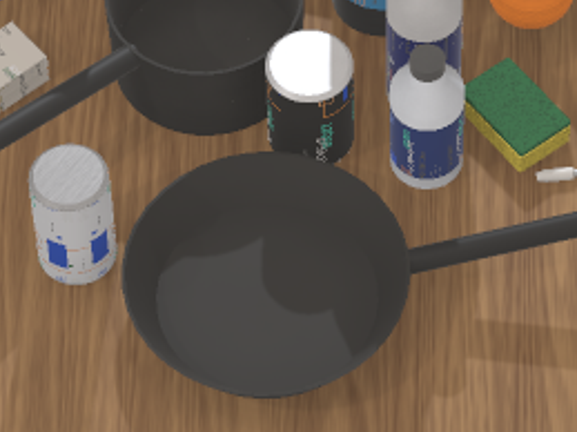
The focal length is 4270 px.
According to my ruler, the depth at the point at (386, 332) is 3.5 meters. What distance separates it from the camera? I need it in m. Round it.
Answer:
3.5 meters
